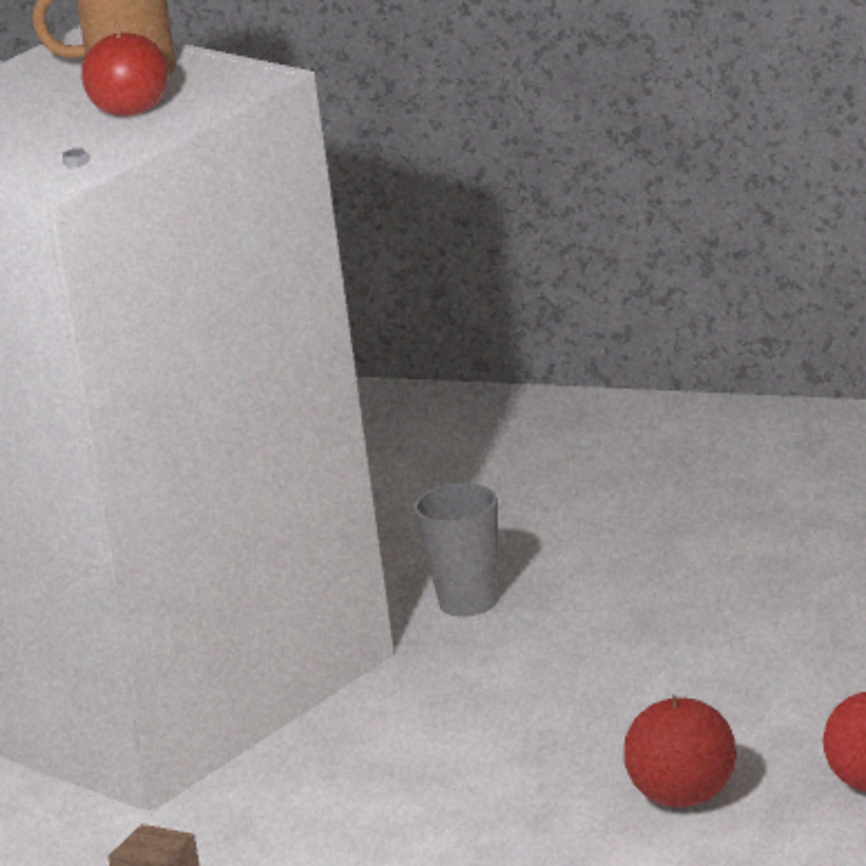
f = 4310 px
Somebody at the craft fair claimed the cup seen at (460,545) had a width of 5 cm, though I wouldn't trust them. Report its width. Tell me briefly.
Maybe 6 cm.
